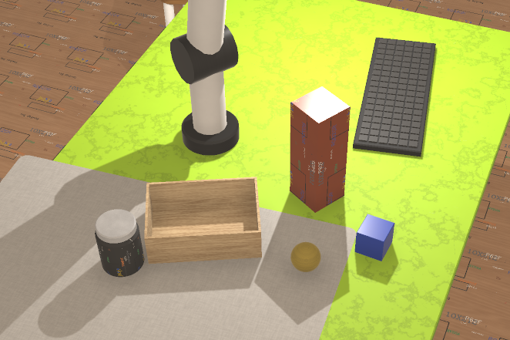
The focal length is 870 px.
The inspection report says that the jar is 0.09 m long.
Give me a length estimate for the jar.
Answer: 0.09 m
